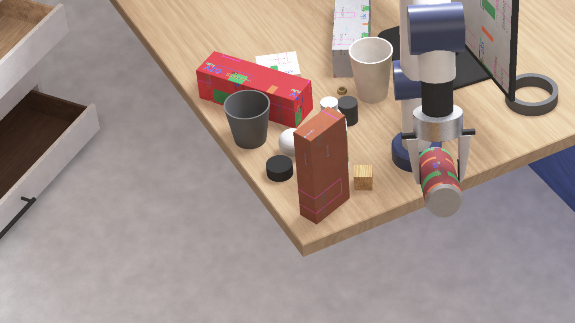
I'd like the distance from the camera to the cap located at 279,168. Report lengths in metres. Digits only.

2.65

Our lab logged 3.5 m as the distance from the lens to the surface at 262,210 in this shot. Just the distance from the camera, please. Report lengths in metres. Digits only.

3.5

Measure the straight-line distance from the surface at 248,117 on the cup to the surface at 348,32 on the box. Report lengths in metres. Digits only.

0.26

